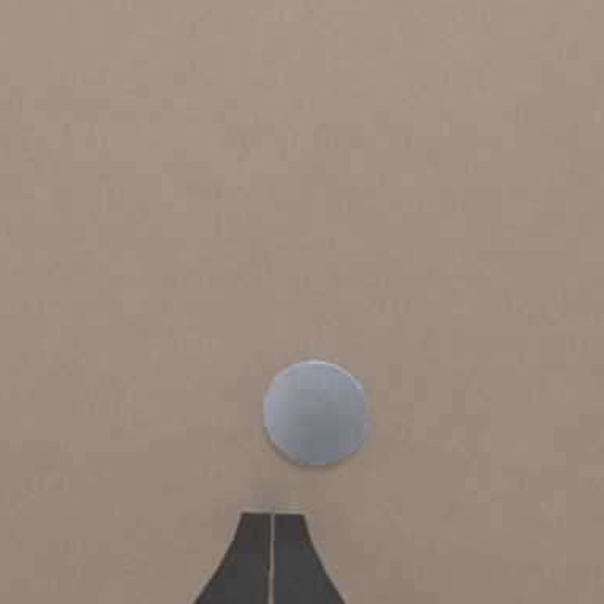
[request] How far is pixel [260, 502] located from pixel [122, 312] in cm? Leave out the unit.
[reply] 5.1
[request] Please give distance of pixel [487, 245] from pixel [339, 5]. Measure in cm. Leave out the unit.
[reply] 5.7
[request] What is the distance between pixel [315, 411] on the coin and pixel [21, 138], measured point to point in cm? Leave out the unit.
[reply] 8.7
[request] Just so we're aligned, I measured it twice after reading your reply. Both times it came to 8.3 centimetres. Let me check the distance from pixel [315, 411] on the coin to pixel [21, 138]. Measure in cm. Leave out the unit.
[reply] 8.3
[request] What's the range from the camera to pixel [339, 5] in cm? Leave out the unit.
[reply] 13.9
